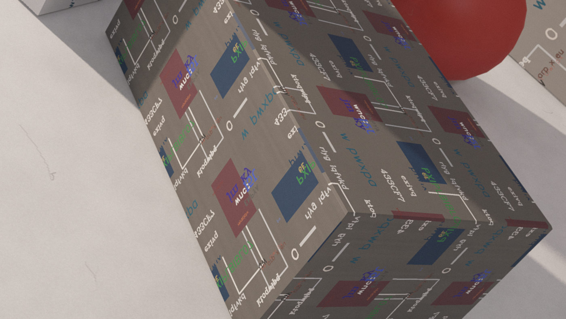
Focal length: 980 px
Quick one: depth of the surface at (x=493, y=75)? Approximately 0.616 m
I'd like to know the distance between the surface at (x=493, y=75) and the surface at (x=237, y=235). Approximately 0.331 m
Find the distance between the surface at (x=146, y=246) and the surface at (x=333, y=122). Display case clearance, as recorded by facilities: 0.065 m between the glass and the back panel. Approximately 0.076 m
